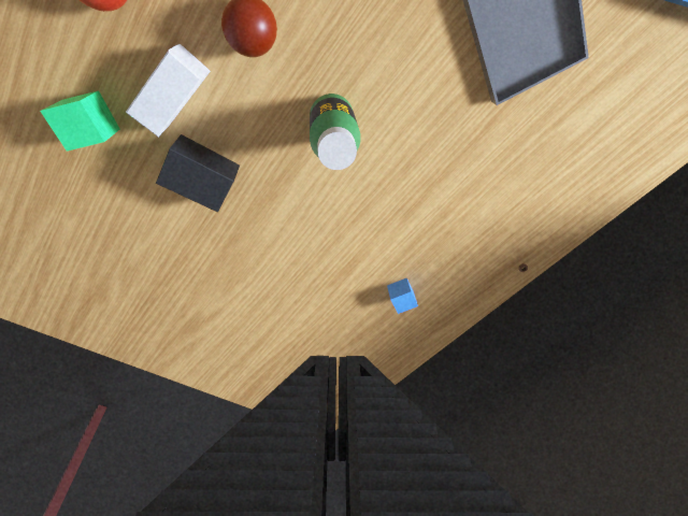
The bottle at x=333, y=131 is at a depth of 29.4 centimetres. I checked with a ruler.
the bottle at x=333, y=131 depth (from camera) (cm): 29.4
